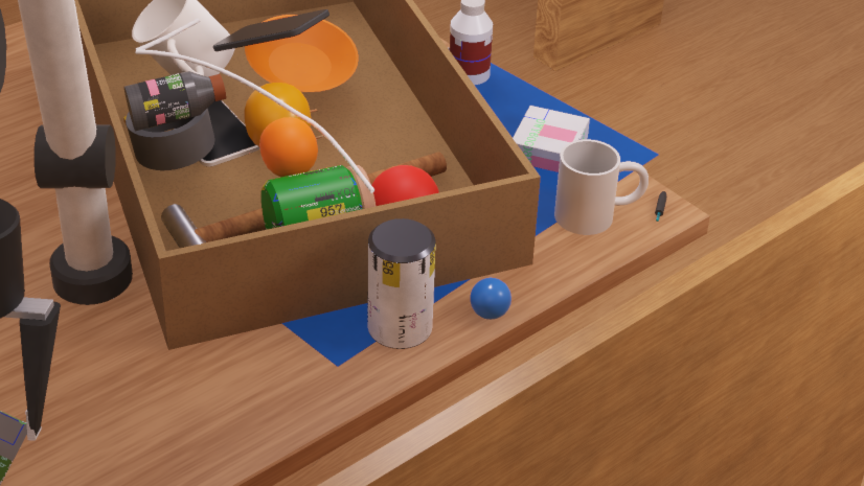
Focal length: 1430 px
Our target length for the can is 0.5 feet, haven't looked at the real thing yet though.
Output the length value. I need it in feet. 0.4 feet
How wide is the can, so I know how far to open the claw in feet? 0.2 feet
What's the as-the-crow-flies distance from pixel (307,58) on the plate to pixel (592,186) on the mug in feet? 1.4 feet
